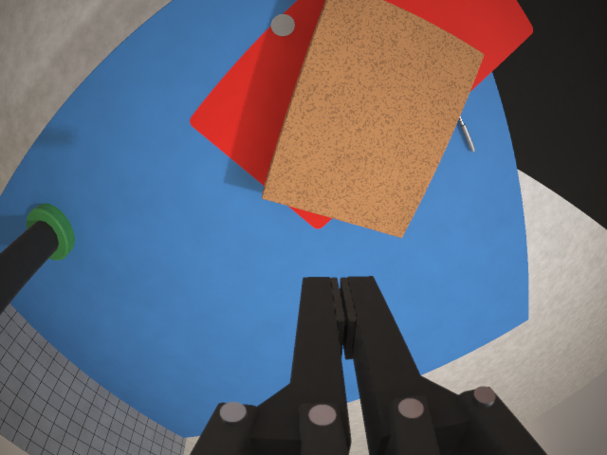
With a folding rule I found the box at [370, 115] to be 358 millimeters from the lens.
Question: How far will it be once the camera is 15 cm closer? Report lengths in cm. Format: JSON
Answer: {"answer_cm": 20.8}

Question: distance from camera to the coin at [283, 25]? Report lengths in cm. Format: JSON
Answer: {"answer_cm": 34.8}

